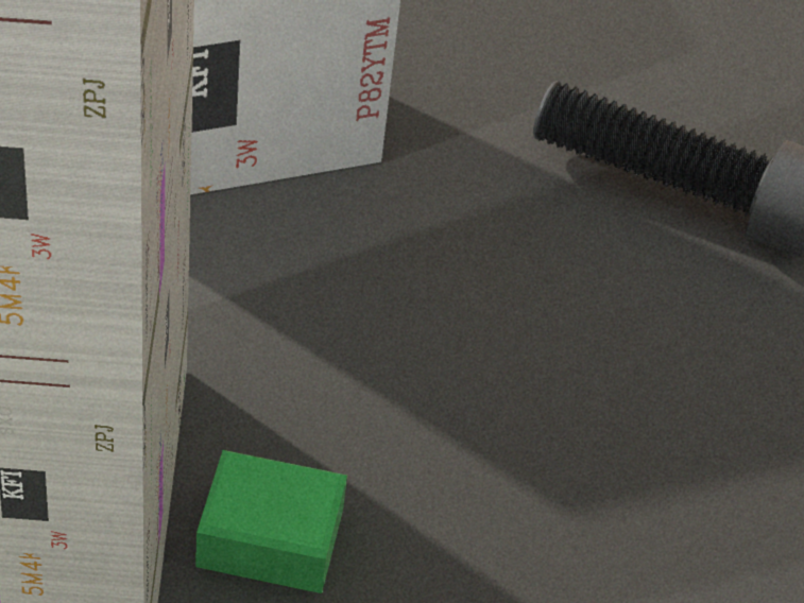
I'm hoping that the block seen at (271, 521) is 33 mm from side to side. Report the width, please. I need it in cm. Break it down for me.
Depth ≈ 38.3 cm
Edges: (205, 507), (336, 534)
Span in pixels = sqrt((336 - 205)^2 + (534 - 507)^2) = 134 px
Focal length ≈ 1890 px
Actual span = depth * span in pixels / focal length = 38.3 * 134 / 1890 = 2.7 cm
